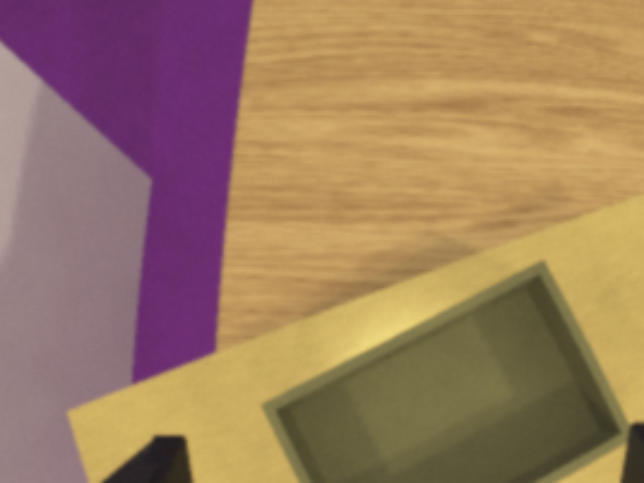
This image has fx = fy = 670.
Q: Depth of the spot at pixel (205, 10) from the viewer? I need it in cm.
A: It's roughly 128.7 centimetres from the lens.
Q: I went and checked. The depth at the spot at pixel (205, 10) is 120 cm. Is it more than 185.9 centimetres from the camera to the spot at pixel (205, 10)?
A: No.
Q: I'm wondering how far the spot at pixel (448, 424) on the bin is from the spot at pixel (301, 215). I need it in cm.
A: Straight line: 15.9 centimetres.
